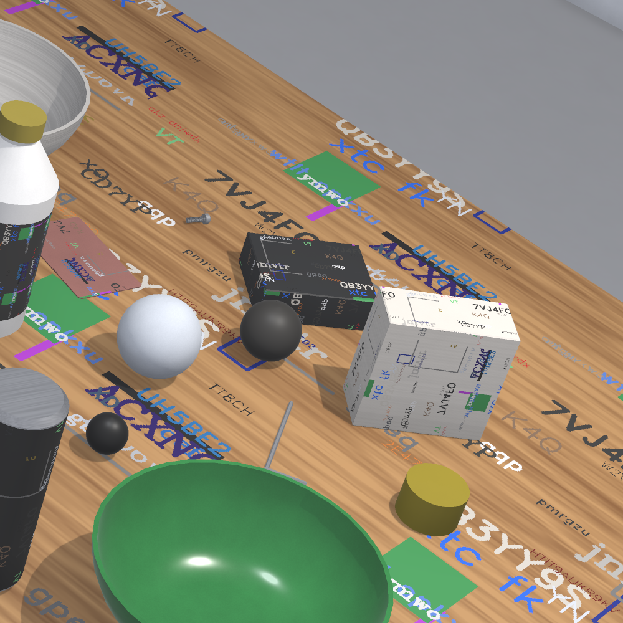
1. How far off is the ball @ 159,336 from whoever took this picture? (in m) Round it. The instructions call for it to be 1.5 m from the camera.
about 1.6 m
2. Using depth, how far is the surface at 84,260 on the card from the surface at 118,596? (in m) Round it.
about 0.4 m
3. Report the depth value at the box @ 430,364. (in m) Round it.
about 1.6 m
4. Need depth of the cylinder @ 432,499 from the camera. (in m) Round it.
about 1.6 m
